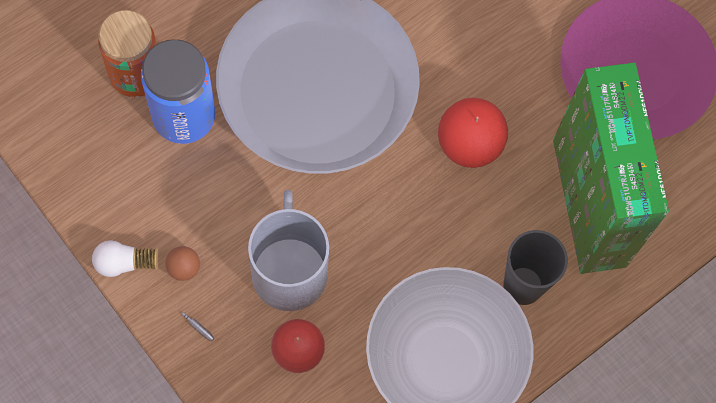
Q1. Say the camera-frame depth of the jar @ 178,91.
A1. Around 5.3 ft.

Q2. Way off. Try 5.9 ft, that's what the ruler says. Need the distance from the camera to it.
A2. 5.9 ft.

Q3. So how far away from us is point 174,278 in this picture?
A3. Around 6.1 ft.

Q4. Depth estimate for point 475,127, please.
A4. Around 6.2 ft.

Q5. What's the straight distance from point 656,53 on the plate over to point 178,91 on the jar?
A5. Around 2.2 ft.

